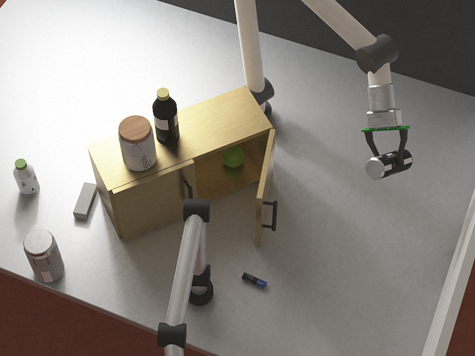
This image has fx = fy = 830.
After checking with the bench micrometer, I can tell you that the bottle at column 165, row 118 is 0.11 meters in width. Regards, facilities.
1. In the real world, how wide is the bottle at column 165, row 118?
The stated value is 0.11 meters.
